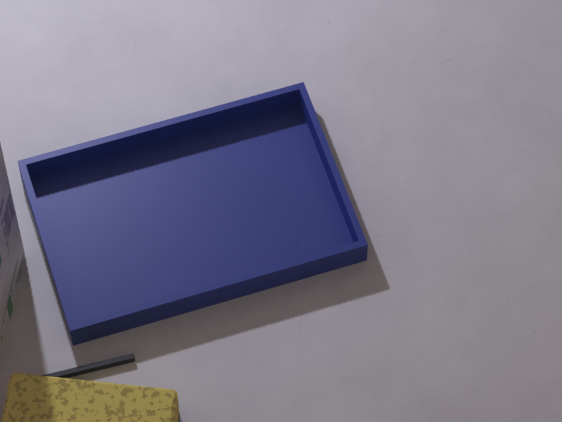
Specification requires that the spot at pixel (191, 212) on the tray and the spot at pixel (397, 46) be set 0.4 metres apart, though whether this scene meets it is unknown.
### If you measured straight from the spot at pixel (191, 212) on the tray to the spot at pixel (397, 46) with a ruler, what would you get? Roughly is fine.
roughly 0.2 metres

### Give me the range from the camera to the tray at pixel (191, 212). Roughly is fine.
roughly 1.5 metres

